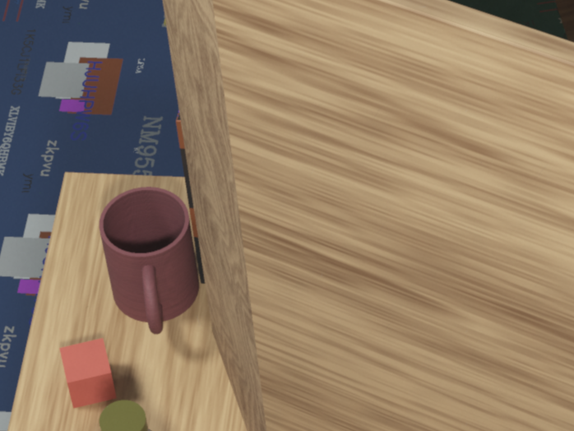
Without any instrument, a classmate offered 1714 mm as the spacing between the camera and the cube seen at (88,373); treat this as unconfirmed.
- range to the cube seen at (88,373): 1610 mm
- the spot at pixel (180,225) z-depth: 1669 mm
